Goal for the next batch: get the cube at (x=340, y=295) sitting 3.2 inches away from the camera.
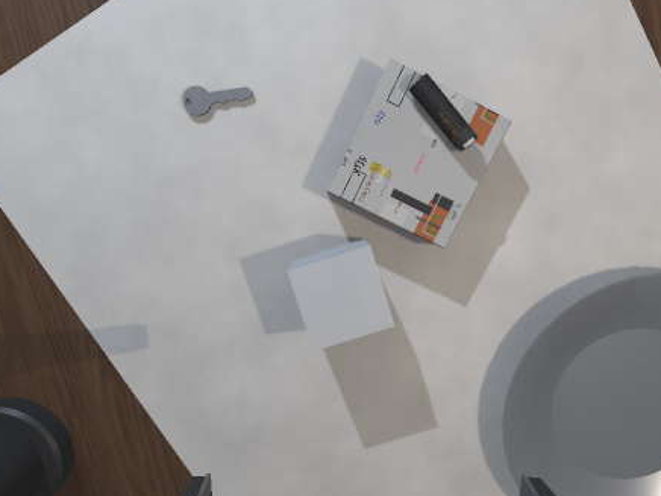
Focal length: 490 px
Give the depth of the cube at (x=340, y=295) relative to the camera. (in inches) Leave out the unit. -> 11.9
